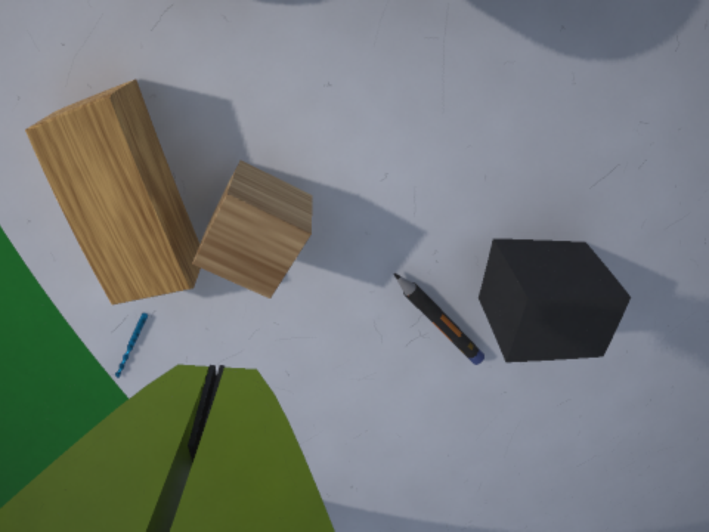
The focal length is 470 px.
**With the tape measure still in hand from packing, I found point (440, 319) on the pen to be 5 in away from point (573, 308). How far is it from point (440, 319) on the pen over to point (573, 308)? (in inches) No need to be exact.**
5 in.

